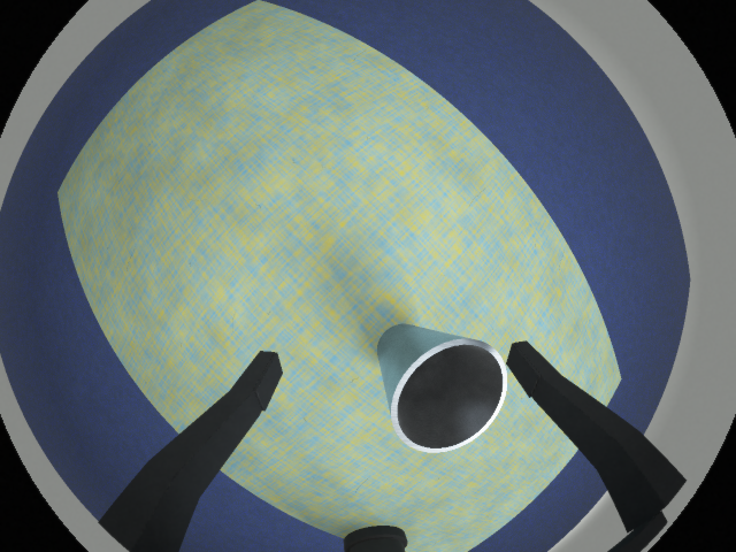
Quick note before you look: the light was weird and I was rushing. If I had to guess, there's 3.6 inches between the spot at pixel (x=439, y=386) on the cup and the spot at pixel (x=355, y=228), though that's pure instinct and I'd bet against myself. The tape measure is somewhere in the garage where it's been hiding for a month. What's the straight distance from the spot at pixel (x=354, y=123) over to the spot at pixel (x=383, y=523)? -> They're about 19.2 inches apart.
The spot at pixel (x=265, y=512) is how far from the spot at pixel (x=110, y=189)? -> ~58 inches
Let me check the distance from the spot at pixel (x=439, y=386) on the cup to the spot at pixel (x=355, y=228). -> Roughly 5.8 inches in a straight line.
